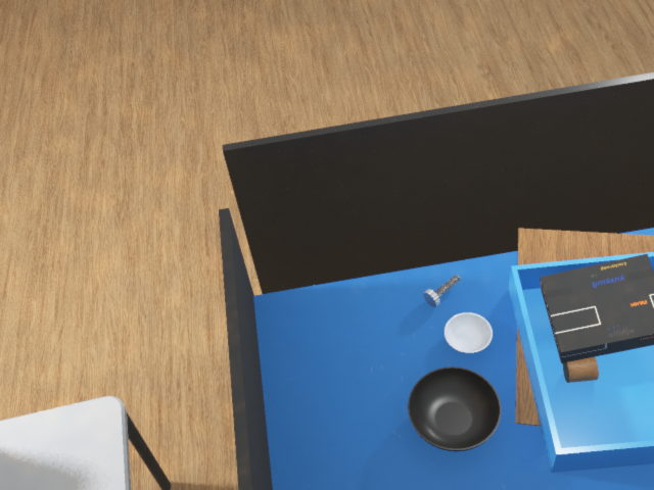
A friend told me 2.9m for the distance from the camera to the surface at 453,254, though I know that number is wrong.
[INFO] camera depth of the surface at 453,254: 2.22m
